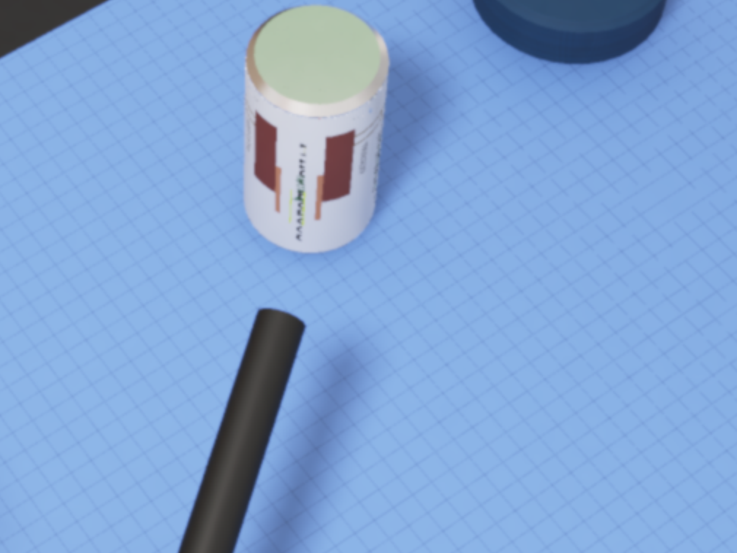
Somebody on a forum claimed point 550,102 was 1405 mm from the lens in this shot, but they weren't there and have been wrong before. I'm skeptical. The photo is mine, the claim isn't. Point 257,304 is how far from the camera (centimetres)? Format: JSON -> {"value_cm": 104.6}
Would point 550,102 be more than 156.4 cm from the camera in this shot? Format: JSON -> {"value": false}
